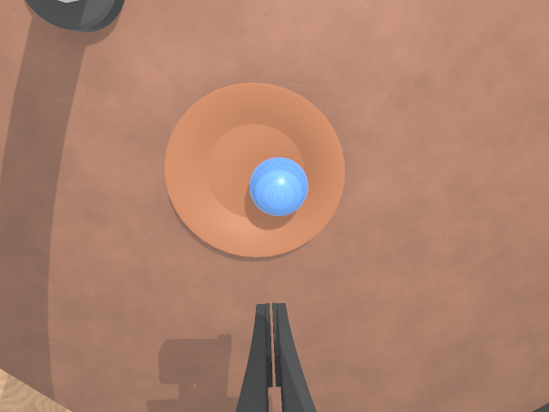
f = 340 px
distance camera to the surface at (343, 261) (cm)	39.4
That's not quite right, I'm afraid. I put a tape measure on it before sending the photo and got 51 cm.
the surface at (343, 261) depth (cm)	51
